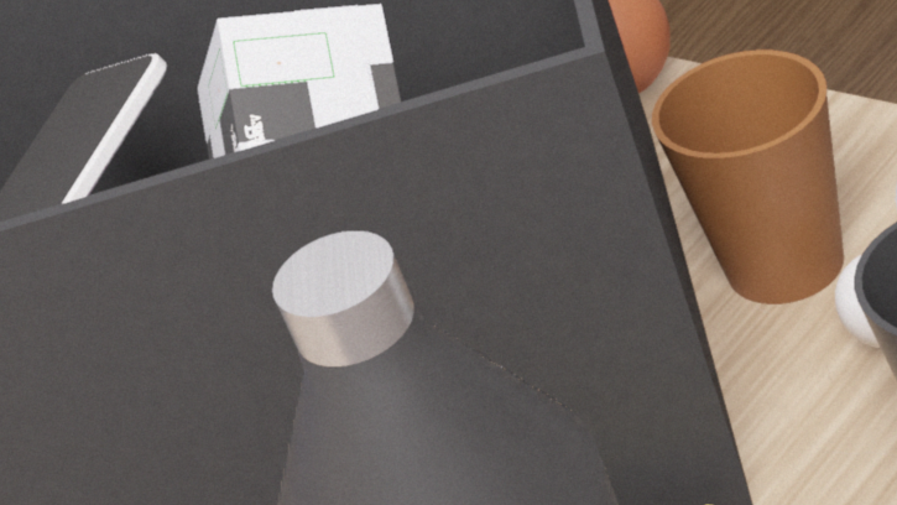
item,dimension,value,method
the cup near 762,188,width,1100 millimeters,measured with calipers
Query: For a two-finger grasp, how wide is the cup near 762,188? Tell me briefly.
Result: About 63 millimeters, going by the photo. Is 1100 millimeters a typo?
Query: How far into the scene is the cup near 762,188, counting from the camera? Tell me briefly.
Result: Roughly 844 millimeters from the viewpoint.
